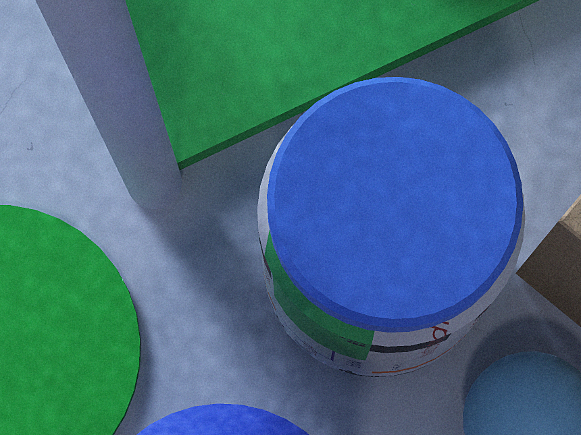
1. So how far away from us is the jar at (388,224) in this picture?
Approximately 0.439 metres.
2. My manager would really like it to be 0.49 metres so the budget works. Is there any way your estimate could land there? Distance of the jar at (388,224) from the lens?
Approximately 0.439 metres.
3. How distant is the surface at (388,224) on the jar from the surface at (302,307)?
Approximately 0.035 metres.
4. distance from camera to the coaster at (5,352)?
Approximately 0.542 metres.
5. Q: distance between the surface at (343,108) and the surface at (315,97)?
Approximately 0.107 metres.
